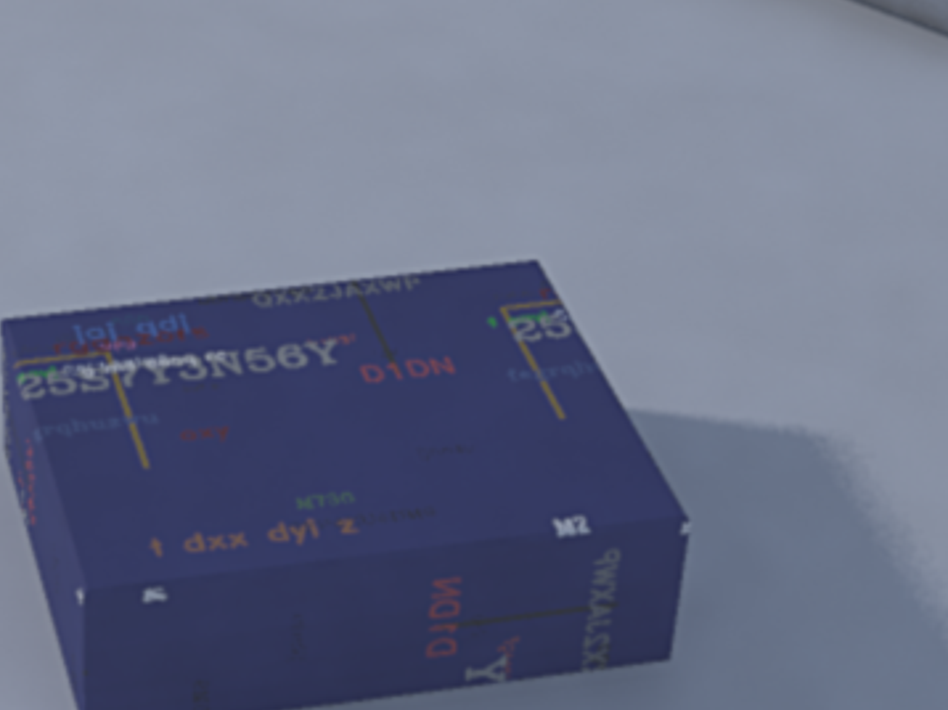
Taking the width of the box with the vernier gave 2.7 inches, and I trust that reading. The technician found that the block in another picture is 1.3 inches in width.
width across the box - 2.7 inches.
